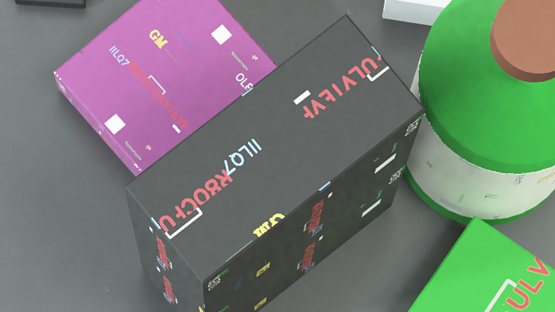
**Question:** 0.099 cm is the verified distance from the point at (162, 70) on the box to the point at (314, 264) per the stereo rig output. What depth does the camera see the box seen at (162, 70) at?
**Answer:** 0.964 m

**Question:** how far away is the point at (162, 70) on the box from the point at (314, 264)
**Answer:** I think there's been a mix-up: it looks like 0.099 m, not 0.099 cm.

